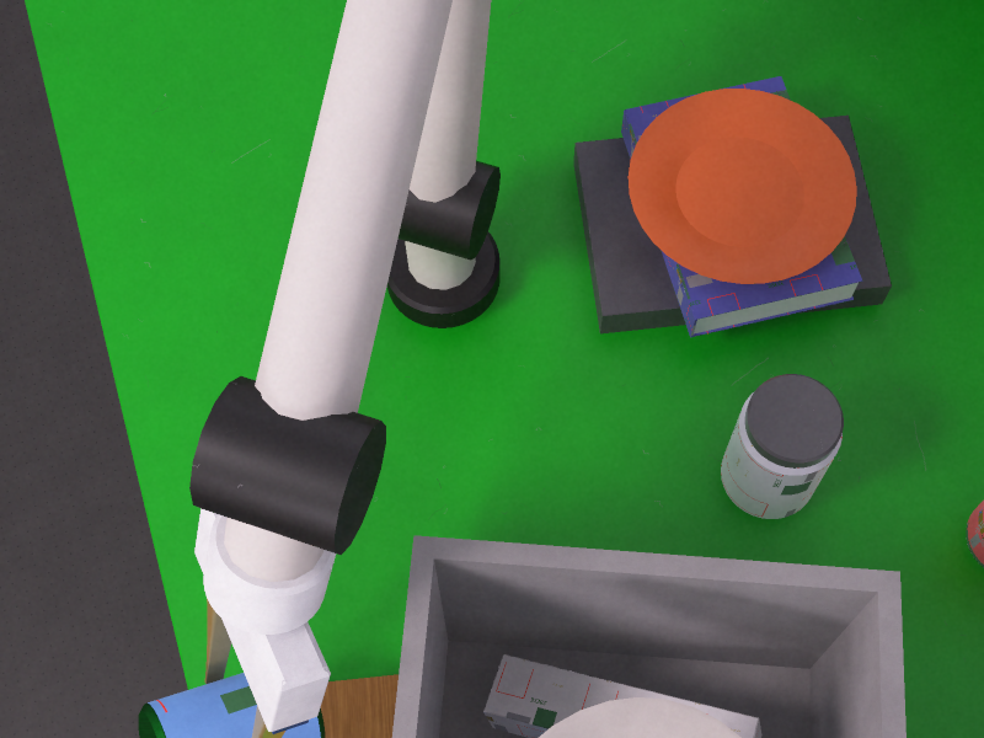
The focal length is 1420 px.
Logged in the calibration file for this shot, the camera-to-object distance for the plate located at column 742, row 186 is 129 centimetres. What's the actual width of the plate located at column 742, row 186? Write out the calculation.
Distance from the camera = 129.0 cm (your figure)
Edge pixels: (629, 186), (855, 186)
Apparent size = 855 − 629 = 226 px
True size = distance from the camera × apparent size ÷ focal length = 129.0 × 226 ÷ 1420 = 20.5 cm
